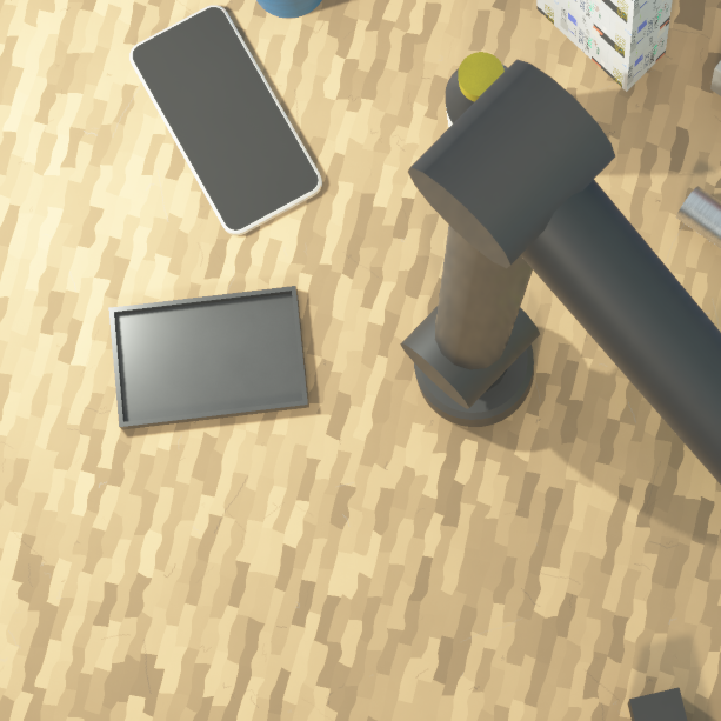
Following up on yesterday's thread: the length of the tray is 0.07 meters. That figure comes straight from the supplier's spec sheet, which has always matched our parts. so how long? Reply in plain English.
It's 0.07 meters long.

